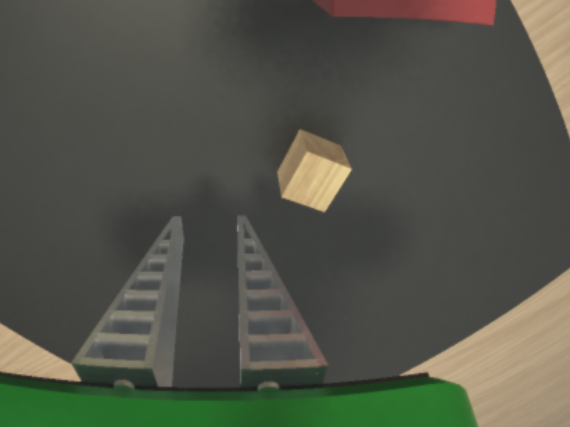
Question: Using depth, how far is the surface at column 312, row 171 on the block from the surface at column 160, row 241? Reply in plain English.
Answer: The 3D distance between the surface at column 312, row 171 on the block and the surface at column 160, row 241 comes to 0.079 meters.

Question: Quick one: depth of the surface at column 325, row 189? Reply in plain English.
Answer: The surface at column 325, row 189 is at a depth of 0.195 meters.

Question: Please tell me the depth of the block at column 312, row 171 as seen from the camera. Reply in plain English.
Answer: The block at column 312, row 171 sits 0.188 meters from the camera.

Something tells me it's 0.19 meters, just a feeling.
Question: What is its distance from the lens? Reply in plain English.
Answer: The z-distance from the camera to the block at column 312, row 171 is 0.188 meters.

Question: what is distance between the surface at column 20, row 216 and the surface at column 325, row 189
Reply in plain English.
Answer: The Euclidean distance from the surface at column 20, row 216 to the surface at column 325, row 189 measures 0.175 meters.

